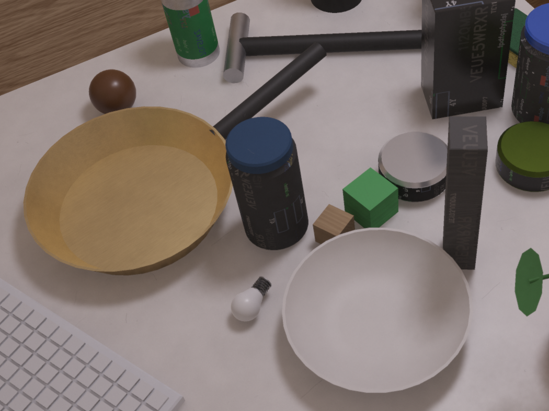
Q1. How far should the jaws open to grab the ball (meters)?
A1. ~0.057 metres

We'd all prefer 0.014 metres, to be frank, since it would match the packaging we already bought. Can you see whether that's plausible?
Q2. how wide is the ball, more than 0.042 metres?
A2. yes

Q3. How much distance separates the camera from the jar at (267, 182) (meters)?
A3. ~0.844 metres

